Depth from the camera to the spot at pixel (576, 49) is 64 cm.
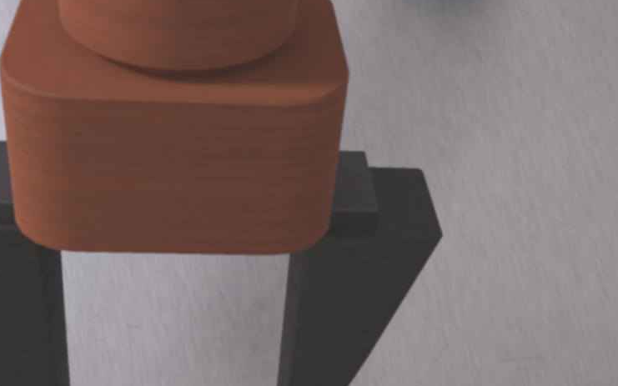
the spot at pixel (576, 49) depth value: 64 cm
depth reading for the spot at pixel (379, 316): 23.4 cm
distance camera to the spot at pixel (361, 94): 63 cm
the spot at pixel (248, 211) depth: 19 cm
